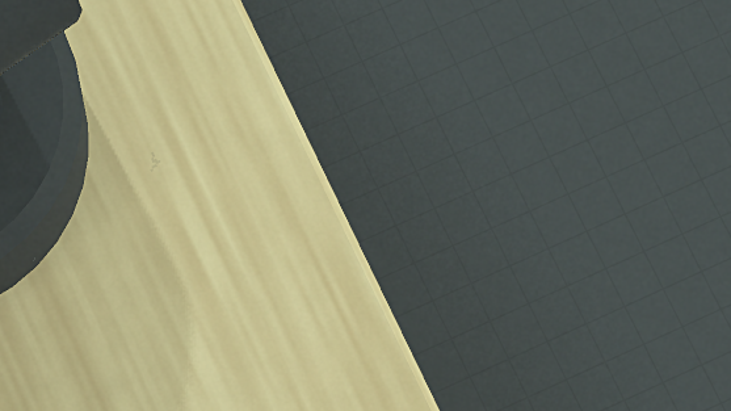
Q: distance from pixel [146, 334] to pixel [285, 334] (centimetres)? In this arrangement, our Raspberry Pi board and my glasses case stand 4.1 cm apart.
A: 3.2 cm
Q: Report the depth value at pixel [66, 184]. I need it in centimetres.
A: 79.3 cm
